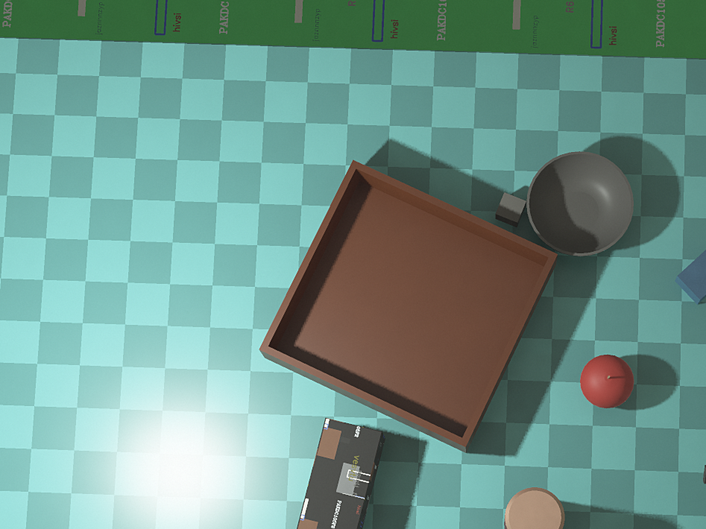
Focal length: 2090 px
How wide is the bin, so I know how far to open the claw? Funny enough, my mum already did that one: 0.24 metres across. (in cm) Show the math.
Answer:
Real size = 24.0 cm (given)
So the width is 24.0 cm.
